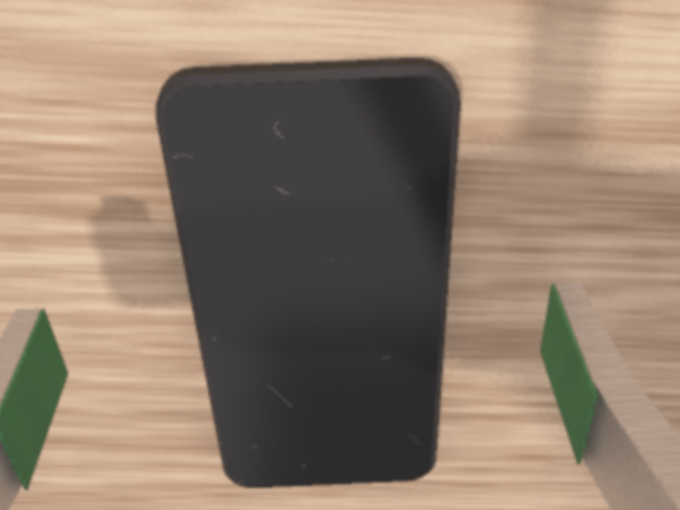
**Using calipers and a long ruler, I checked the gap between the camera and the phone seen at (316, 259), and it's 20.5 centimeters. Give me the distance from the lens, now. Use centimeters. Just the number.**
20.5

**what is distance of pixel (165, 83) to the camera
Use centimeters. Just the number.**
17.8

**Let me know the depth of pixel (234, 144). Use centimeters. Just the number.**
18.4

